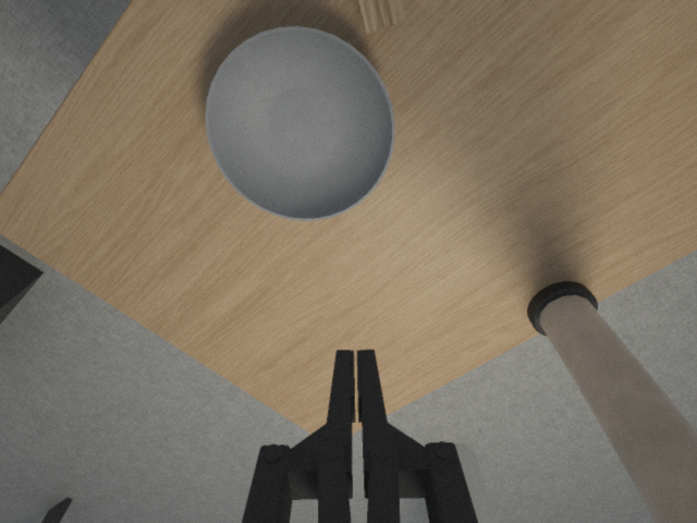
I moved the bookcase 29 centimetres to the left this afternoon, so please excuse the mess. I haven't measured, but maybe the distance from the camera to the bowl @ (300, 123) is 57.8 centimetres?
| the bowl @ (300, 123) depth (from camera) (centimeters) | 42.1 |
